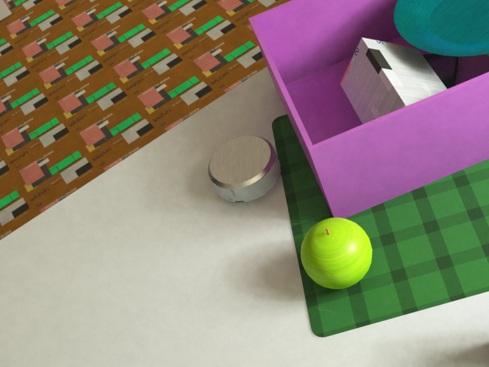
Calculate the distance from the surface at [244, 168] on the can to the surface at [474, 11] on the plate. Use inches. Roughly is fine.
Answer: about 13 inches
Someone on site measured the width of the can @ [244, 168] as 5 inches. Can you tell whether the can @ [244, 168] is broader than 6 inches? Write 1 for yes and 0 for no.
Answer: 0
